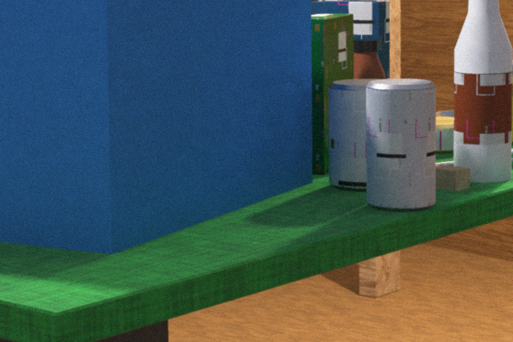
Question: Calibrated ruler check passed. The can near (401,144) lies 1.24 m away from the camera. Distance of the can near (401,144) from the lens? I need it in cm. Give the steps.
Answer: Depth = 124.0 cm (your figure)
No estimate is needed, so the answer is 124.0 cm.
